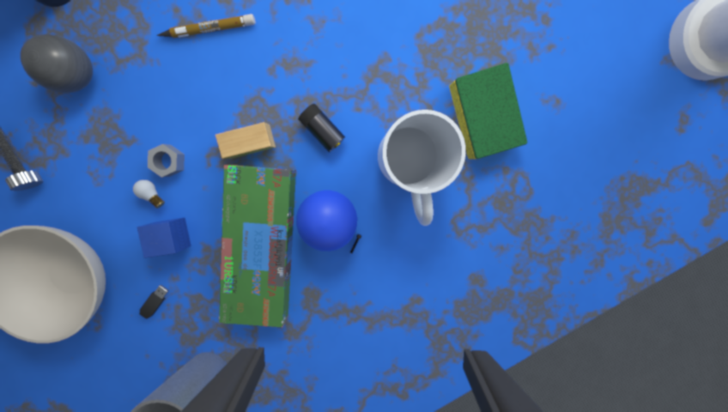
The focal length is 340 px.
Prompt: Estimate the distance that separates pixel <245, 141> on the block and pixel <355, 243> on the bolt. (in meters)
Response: About 0.169 m

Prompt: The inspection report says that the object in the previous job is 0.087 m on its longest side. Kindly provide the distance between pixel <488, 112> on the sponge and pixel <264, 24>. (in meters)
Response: About 0.265 m

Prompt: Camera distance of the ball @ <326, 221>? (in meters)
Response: About 0.336 m

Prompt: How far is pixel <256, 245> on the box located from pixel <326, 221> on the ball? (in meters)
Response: About 0.095 m

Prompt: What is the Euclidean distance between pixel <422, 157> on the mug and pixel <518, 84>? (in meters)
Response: About 0.137 m

